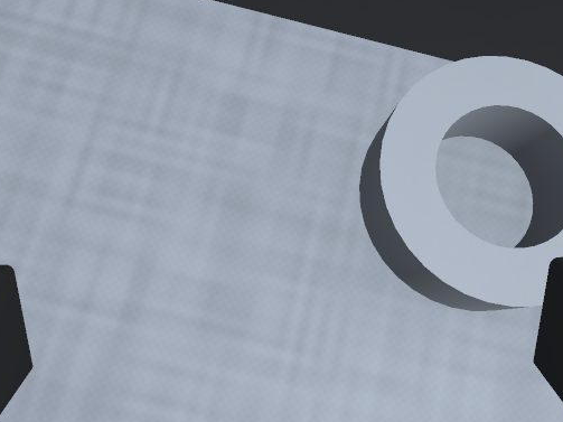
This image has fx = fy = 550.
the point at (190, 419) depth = 119 millimetres
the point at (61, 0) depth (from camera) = 139 millimetres
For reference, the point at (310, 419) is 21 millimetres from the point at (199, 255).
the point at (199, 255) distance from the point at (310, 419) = 21 millimetres
